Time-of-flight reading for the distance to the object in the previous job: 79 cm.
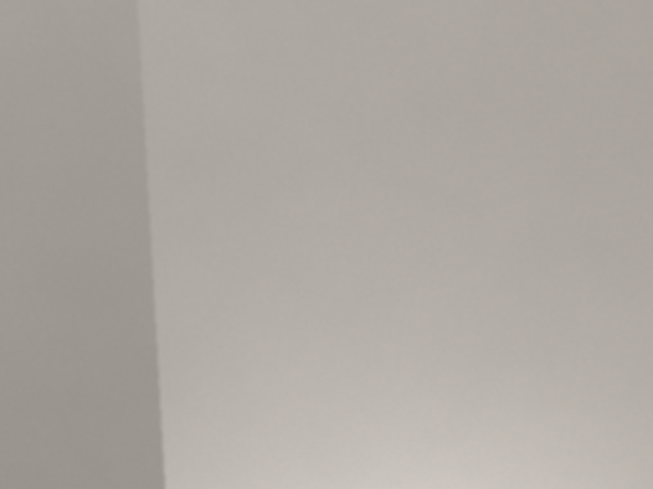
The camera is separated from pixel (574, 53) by 22 cm.
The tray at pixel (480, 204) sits 23 cm from the camera.
